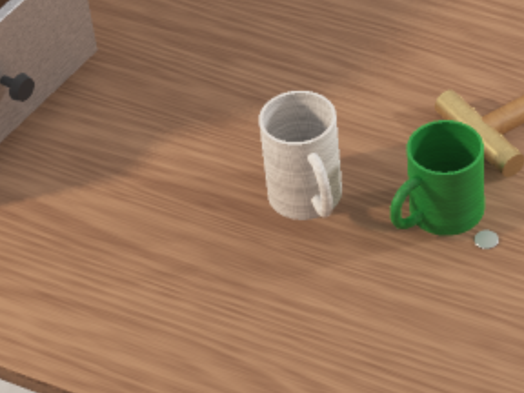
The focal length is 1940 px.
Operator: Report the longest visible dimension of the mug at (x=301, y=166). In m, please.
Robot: 0.12 m
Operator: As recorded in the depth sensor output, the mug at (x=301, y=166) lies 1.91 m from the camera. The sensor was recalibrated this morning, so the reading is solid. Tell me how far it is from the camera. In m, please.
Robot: 1.91 m
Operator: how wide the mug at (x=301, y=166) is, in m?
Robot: 0.07 m
